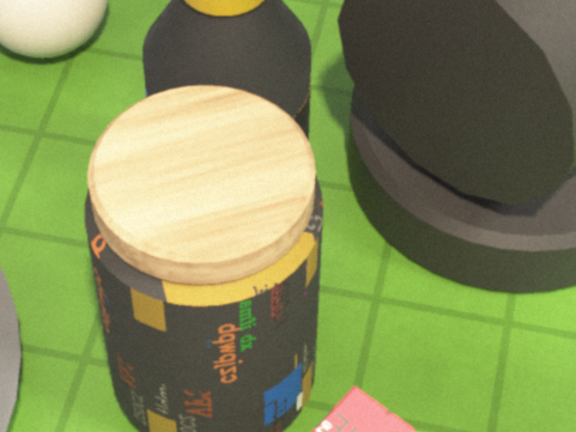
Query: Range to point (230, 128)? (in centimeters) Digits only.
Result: 44.6
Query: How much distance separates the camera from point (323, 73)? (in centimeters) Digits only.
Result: 62.5
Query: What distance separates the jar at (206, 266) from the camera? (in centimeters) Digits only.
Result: 42
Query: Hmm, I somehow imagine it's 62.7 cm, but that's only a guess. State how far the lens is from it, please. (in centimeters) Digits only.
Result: 42
